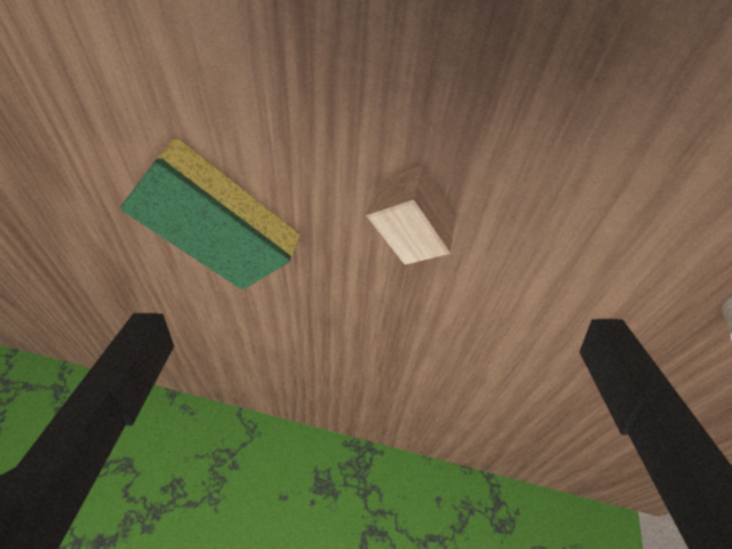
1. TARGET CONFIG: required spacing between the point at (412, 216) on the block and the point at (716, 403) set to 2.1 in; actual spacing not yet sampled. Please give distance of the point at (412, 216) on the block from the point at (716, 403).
The distance is about 11.9 in.
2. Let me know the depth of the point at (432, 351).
Around 15.1 in.
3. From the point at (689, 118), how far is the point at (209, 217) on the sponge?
~9.7 in
